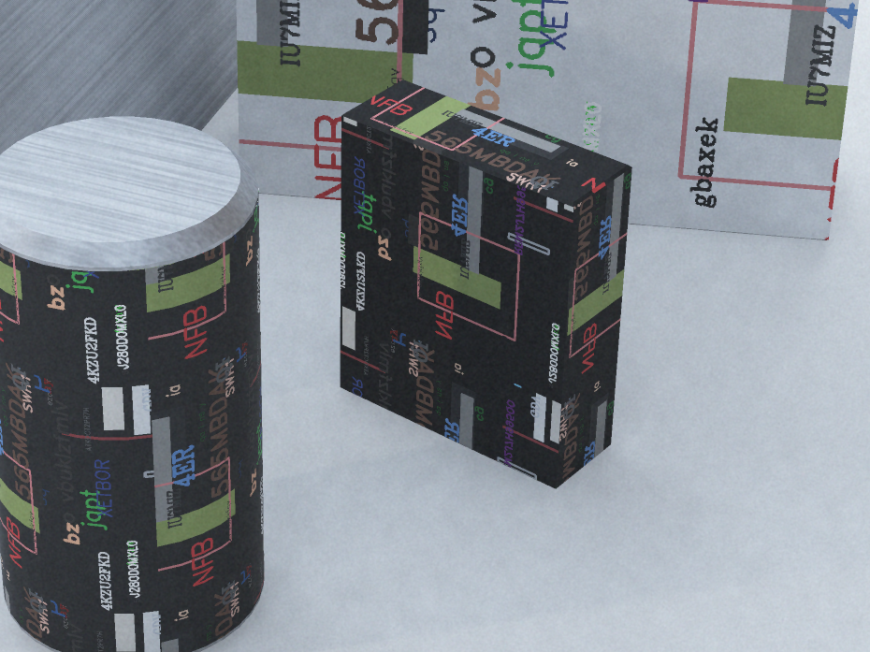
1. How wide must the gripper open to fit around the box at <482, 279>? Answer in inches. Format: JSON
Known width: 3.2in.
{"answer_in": 3.2}
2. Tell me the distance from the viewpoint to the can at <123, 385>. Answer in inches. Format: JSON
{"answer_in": 22.1}
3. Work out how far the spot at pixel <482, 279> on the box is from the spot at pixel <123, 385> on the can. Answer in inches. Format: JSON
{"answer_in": 5.2}
